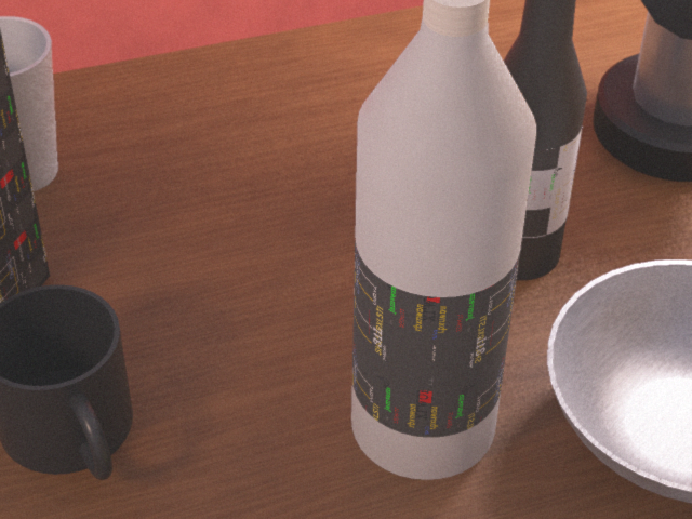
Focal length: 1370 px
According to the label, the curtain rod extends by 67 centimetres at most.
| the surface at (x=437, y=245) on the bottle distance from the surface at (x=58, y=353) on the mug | 29 centimetres |
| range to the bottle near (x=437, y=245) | 67 centimetres |
